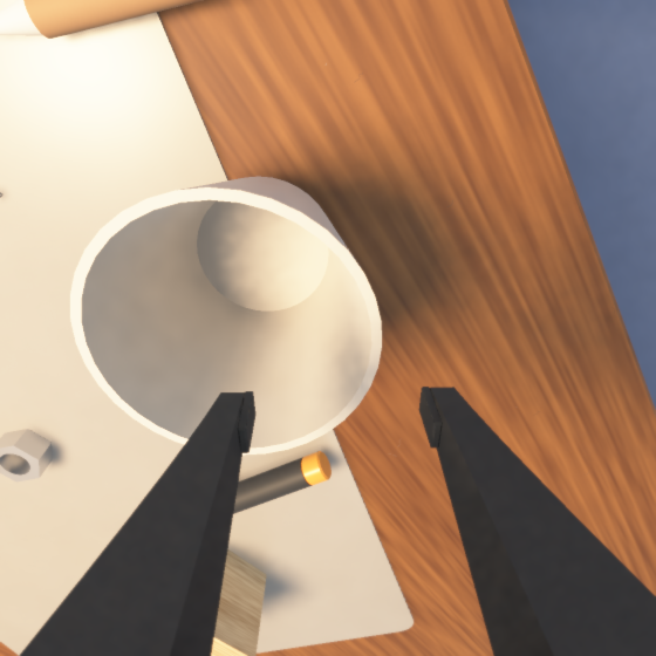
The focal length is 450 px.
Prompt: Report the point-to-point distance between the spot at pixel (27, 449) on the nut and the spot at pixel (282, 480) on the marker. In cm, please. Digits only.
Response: 14.1

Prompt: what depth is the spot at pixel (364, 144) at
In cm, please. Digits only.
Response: 18

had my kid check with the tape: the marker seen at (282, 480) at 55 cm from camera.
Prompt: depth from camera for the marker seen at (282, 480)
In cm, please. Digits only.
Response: 55

